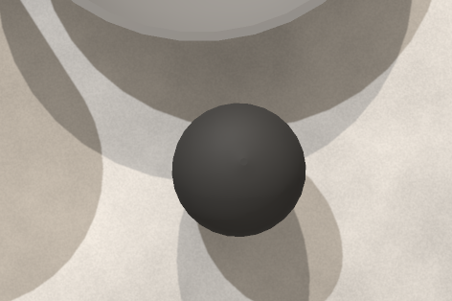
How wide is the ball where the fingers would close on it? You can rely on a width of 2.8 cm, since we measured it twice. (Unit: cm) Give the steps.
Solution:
Physical size ≈ 2.8 cm (as stated)
There's nothing to calculate: the width is 2.8 cm.
